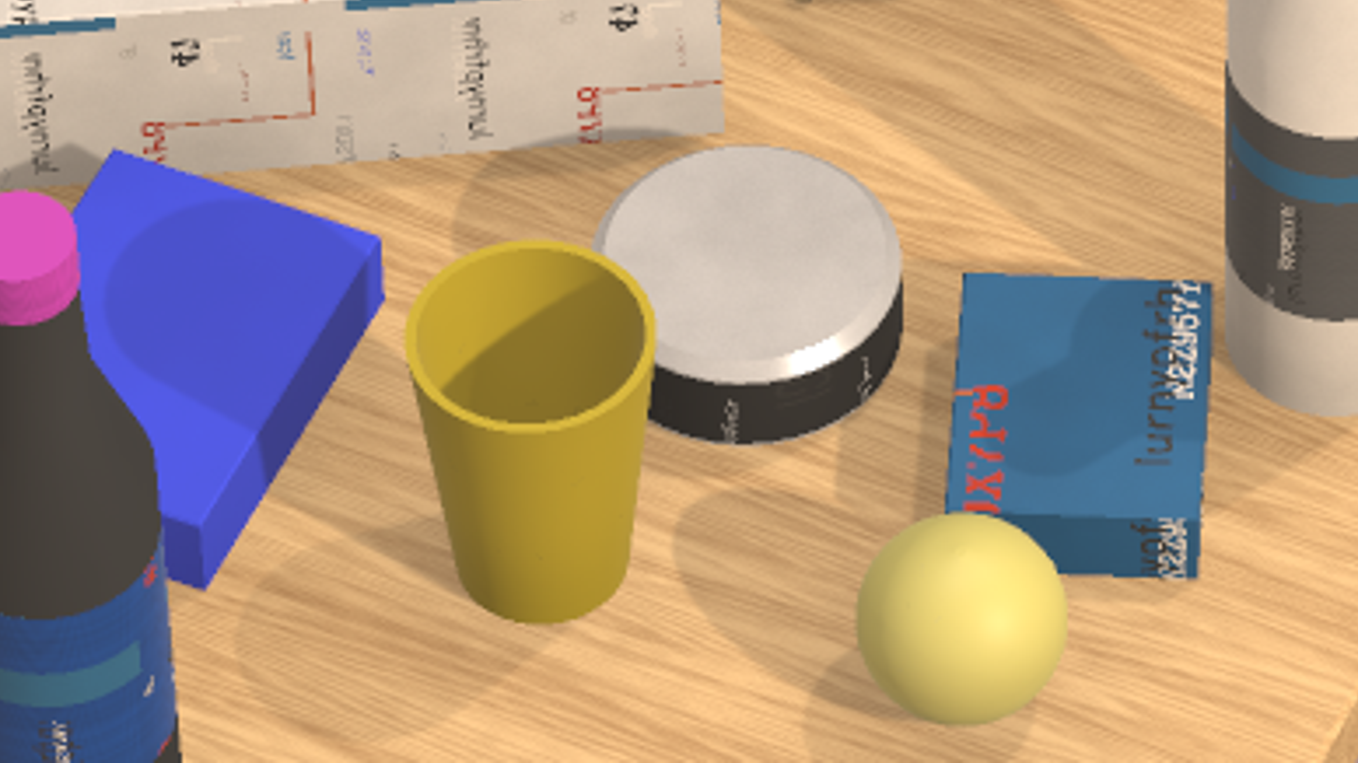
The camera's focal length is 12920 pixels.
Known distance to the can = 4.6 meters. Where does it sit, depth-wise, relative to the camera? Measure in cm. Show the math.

Distance from the camera ≈ 460.0 cm (from the question)
There's nothing to calculate: the depth is 460.0 cm.
